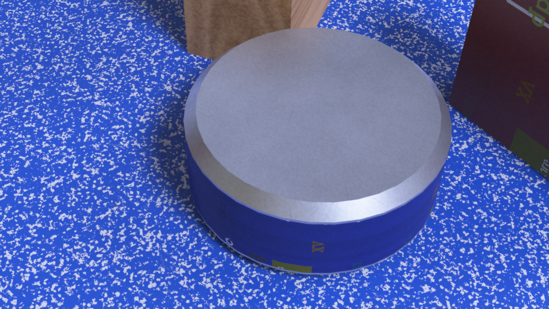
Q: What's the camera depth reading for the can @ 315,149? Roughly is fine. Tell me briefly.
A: Estimated at 0.23 meters.
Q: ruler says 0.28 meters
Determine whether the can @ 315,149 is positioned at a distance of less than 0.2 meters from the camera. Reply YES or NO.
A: NO
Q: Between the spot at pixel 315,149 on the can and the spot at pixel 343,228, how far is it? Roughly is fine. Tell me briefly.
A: 0.03 meters
